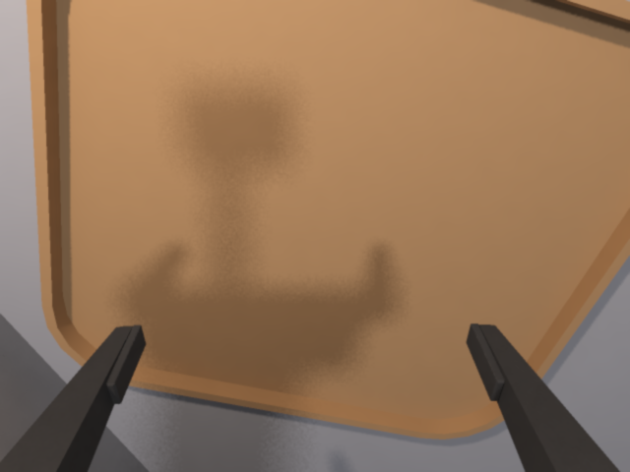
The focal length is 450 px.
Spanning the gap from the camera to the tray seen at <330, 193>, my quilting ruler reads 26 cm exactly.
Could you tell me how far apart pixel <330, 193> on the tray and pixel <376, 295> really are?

I get 8 cm.

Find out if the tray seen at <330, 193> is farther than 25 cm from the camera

yes

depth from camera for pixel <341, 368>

The depth is 33 cm.

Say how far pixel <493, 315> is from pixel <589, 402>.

Straight line: 13 cm.

